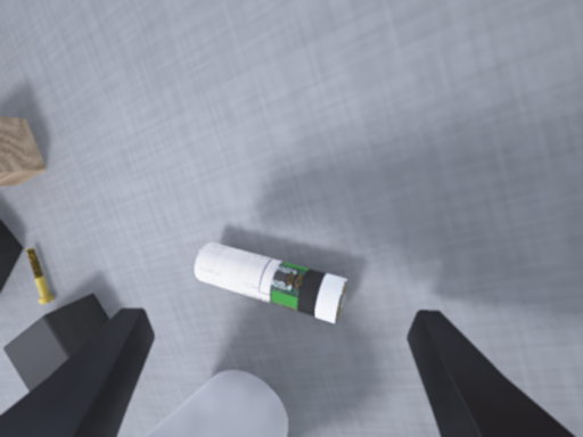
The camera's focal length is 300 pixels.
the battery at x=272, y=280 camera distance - 121 millimeters
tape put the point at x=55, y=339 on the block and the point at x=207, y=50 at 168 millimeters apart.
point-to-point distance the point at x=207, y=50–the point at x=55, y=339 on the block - 168 millimeters
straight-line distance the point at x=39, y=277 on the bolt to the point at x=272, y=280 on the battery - 174 millimeters
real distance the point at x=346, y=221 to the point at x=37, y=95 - 187 millimeters
